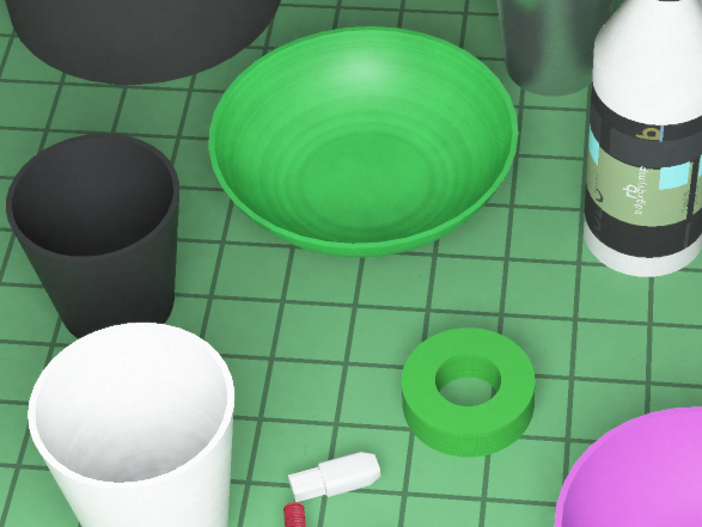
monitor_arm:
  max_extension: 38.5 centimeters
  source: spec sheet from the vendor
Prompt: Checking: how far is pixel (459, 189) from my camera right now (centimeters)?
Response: 102.6 centimeters

